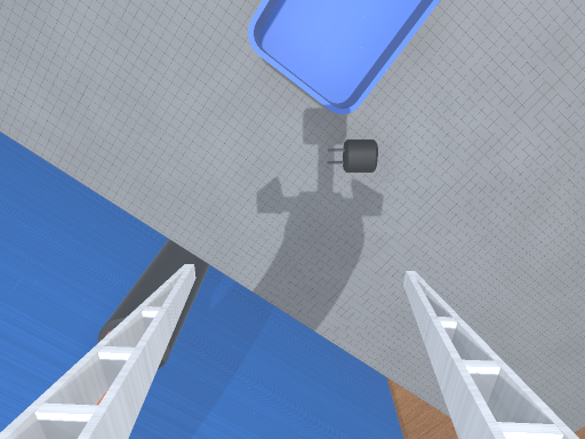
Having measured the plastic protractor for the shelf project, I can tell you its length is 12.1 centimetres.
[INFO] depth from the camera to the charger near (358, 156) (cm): 33.9
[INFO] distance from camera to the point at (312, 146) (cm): 36.4
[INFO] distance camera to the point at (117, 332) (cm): 8.4
